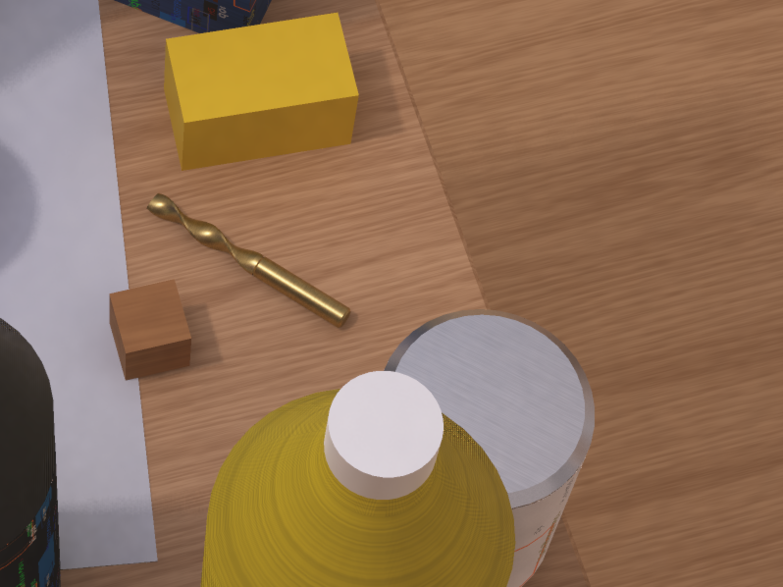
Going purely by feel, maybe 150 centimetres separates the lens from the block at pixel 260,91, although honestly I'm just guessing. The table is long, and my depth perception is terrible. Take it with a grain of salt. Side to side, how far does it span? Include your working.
Depth ~ 108.5 cm
Edges: (168, 105), (353, 76)
Apparent size = sqrt((353 - 168)**2 + (105 - 76)**2) = 187 px
Focal length ~ 2780 px
True size = depth * apparent size / focal length = 108.5 * 187 / 2780 = 7.3 cm
